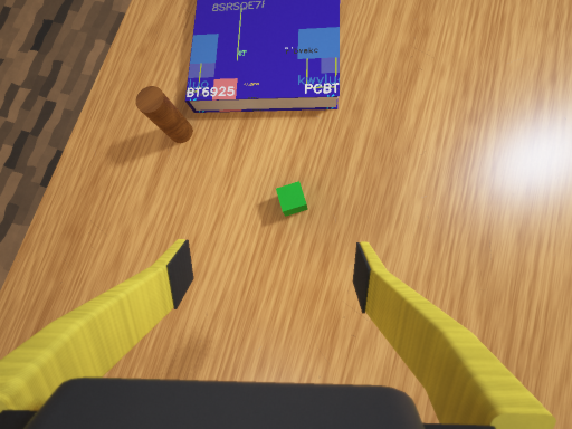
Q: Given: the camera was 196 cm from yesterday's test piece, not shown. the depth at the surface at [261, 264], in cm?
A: Roughly 26 cm from the viewpoint.
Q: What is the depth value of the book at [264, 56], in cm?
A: It's 27 cm away.
